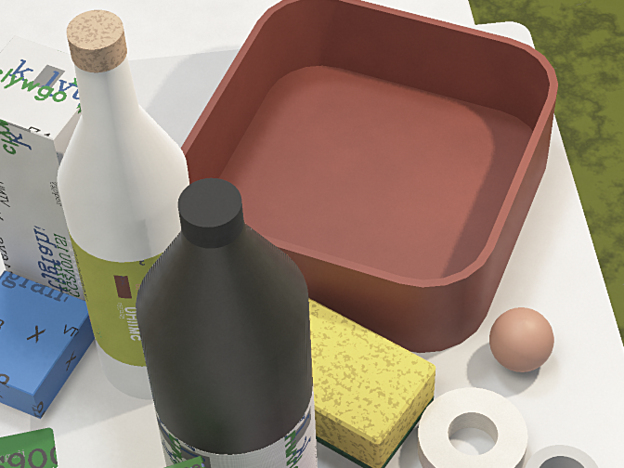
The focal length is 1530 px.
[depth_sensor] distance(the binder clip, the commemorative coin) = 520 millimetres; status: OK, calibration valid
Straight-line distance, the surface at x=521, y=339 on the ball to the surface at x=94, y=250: 286 millimetres.
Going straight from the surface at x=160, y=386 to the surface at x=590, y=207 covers 1215 millimetres.
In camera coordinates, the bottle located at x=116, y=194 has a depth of 860 millimetres.
